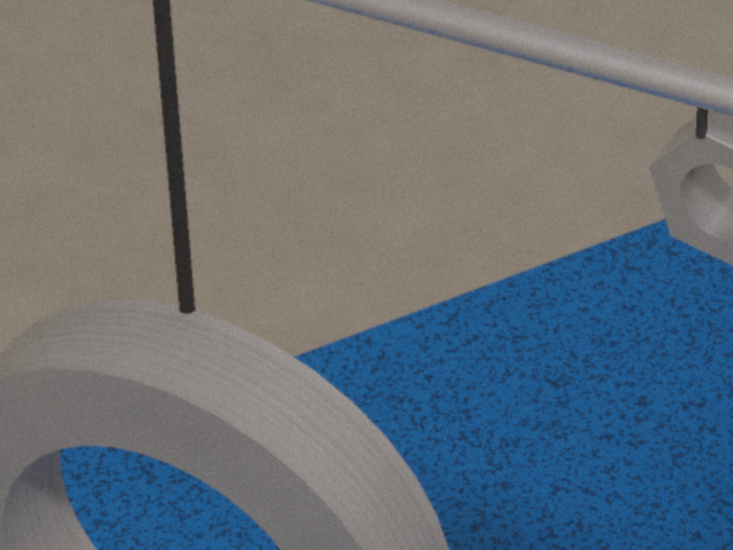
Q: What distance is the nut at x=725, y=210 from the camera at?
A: 0.6 m
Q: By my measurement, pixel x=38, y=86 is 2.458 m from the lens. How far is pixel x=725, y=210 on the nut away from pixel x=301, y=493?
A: 0.102 m
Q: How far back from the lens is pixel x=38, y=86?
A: 2.458 m
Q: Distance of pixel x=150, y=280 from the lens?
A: 2.277 m
